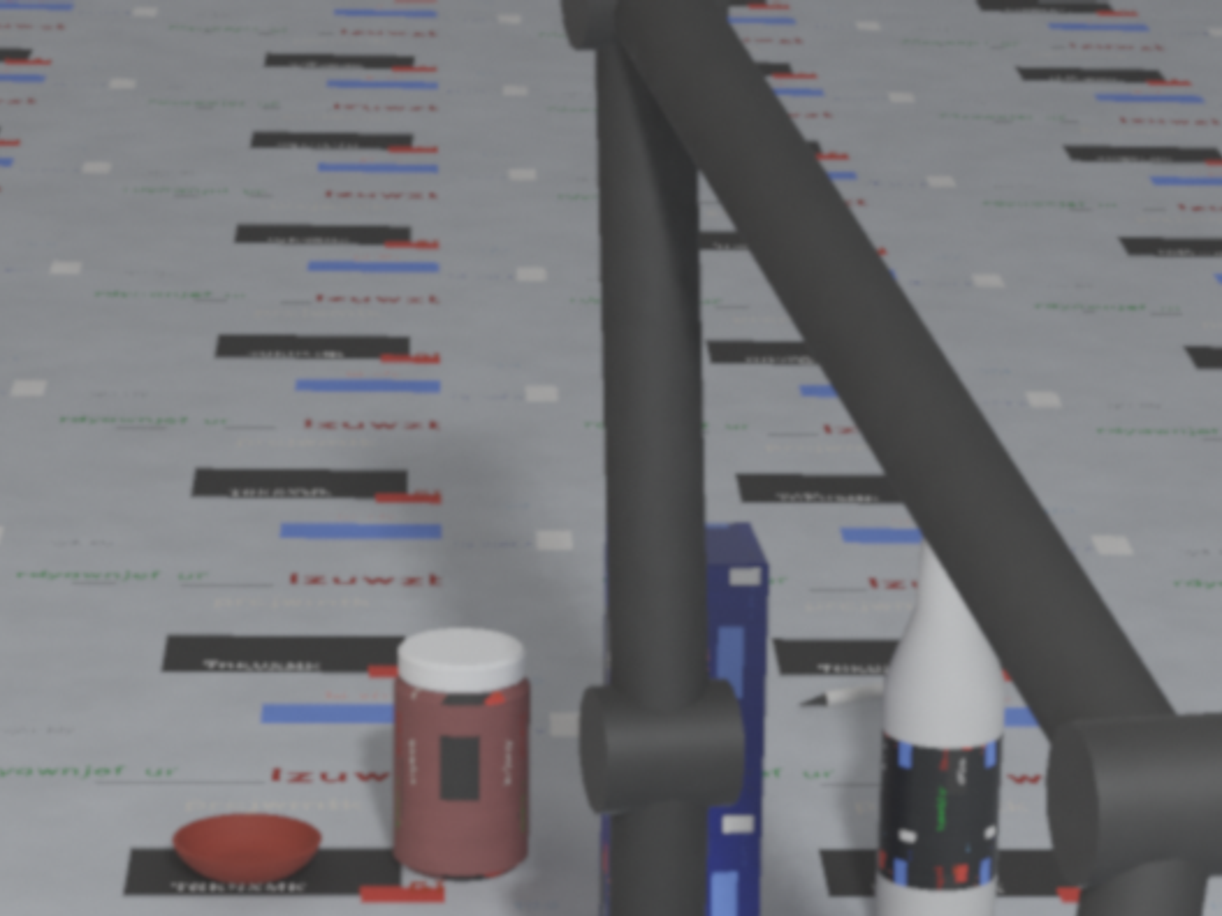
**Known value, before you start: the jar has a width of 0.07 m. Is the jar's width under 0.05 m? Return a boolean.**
False

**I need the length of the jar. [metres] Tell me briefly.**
0.13 m.

